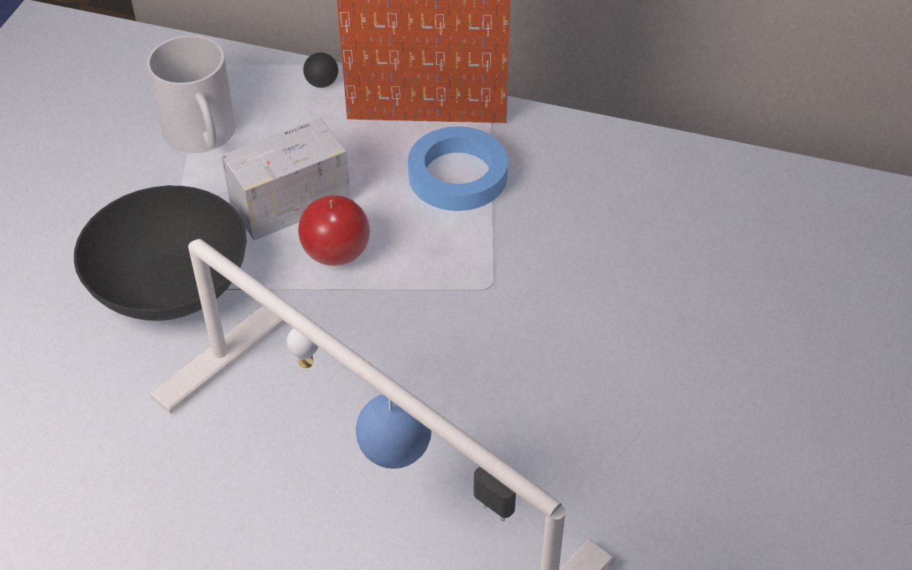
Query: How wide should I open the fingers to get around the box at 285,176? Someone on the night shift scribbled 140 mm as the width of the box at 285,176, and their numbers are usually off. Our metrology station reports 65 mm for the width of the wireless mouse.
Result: 90 mm
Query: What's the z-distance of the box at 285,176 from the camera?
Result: 1426 mm
